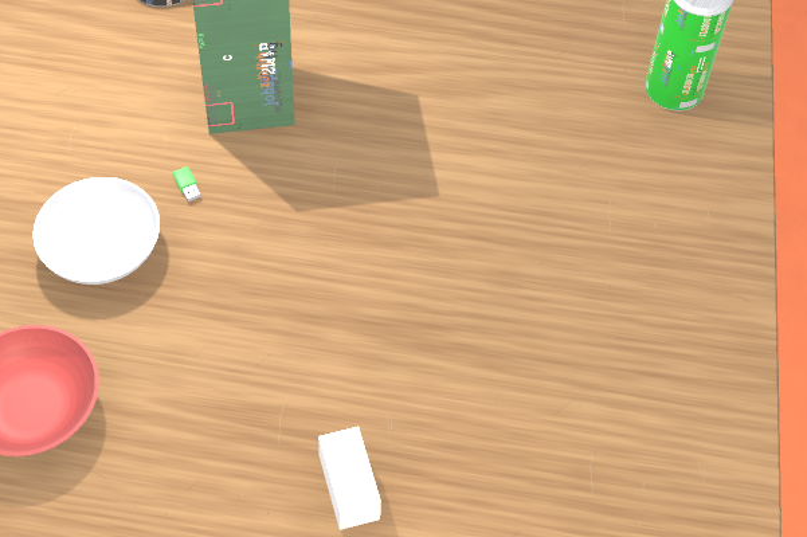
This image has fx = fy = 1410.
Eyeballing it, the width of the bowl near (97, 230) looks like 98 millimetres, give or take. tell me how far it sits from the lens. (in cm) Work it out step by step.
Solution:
Actual size ≈ 10.2 cm
Edge pixels: (34, 230), (159, 230)
Apparent size = 159 - 34 = 125 px
Distance = focal length * actual size / apparent size = 1410 * 10.2 / 125 = 115.1 cm
